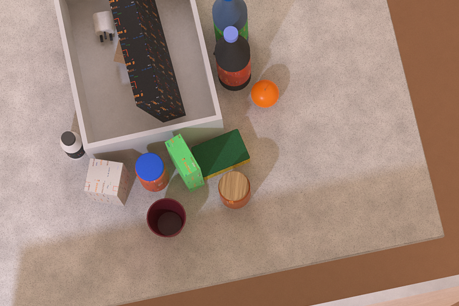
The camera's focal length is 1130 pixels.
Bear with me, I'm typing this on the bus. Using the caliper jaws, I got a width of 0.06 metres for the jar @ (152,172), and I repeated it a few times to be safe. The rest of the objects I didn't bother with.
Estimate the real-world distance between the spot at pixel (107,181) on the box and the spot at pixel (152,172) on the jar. ~0.09 metres
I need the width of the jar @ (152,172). 0.06 metres
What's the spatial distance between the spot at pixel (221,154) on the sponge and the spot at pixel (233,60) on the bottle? ~0.22 metres
